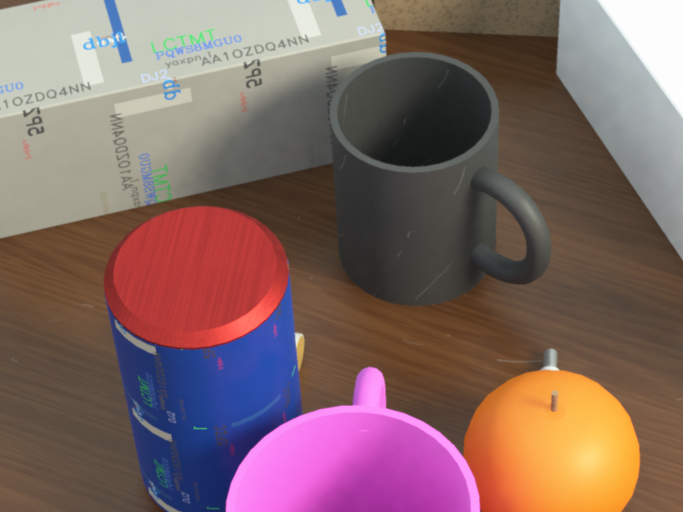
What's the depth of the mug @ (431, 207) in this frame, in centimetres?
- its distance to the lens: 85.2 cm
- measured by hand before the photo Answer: 85.2 cm
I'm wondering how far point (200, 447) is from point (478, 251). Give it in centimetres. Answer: About 17.4 cm
